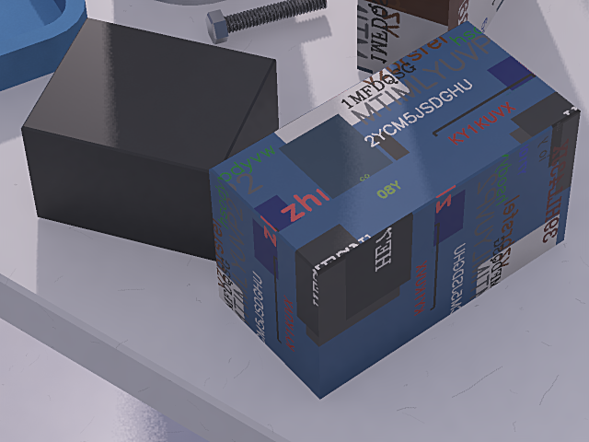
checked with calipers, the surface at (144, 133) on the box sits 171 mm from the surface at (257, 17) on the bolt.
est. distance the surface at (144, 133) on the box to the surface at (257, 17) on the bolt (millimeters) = 171
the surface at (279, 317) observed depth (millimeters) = 947
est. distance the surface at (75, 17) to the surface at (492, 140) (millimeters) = 293
